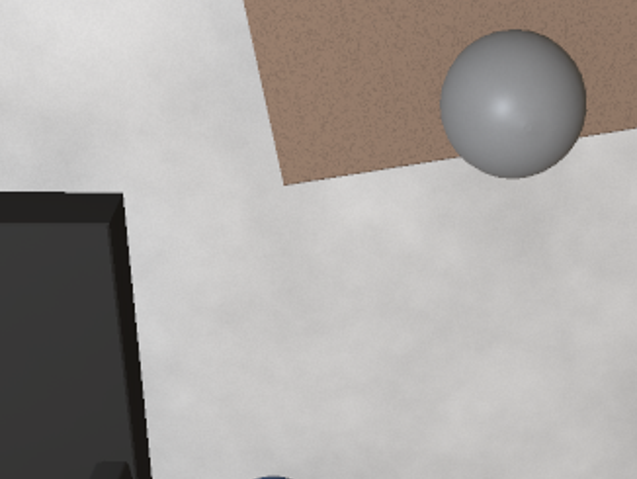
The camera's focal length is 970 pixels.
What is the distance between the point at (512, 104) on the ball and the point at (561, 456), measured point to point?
The straight-line distance between the point at (512, 104) on the ball and the point at (561, 456) is 220 mm.
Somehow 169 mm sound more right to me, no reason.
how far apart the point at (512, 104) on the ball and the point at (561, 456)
The Euclidean distance from the point at (512, 104) on the ball to the point at (561, 456) measures 220 mm.
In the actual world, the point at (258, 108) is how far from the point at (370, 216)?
The point at (258, 108) and the point at (370, 216) are 58 mm apart.
